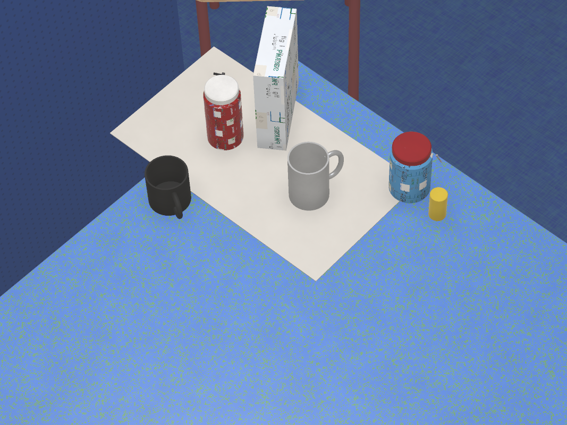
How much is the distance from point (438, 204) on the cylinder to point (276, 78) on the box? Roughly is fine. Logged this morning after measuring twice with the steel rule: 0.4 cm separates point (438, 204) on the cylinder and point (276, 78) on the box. It looks closer to 0.4 m, so I'd double-check that 0.4 cm.
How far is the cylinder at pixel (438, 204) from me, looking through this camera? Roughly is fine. approximately 3 m
